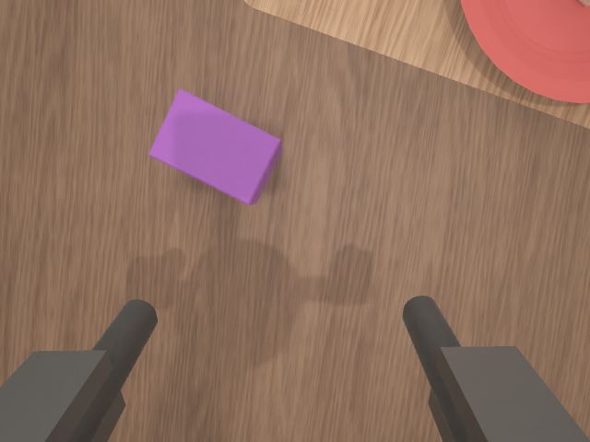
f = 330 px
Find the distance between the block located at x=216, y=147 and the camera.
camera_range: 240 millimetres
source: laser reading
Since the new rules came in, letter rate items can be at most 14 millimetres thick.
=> 240 millimetres
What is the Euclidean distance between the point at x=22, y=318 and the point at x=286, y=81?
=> About 326 millimetres
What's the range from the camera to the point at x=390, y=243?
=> About 310 millimetres
